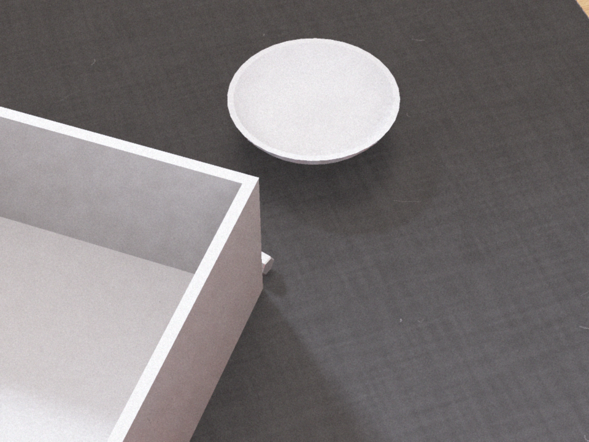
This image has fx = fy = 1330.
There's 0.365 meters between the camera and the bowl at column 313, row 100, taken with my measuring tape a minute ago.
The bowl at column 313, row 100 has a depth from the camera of 0.365 meters.
